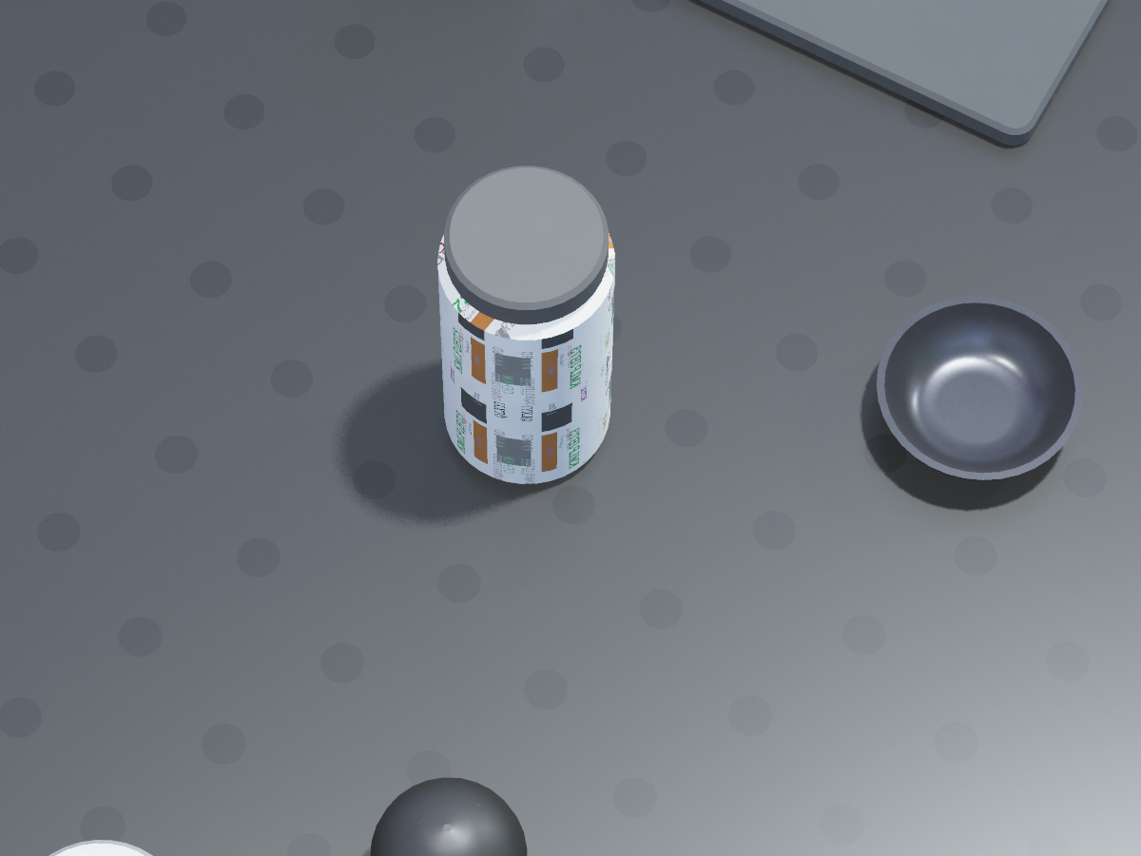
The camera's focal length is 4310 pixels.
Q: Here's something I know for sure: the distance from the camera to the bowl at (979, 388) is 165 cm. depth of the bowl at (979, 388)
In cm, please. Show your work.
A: Depth = 165.0 cm (from the question)
So the depth is 165.0 cm.
